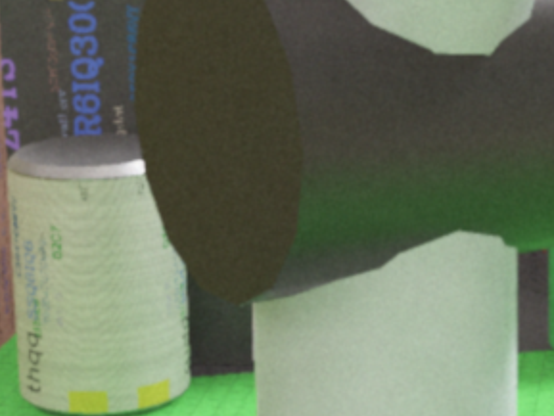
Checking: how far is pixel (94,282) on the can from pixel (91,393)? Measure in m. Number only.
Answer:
0.049
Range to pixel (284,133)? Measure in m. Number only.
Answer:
0.551
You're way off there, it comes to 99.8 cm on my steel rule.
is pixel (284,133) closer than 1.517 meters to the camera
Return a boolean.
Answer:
true
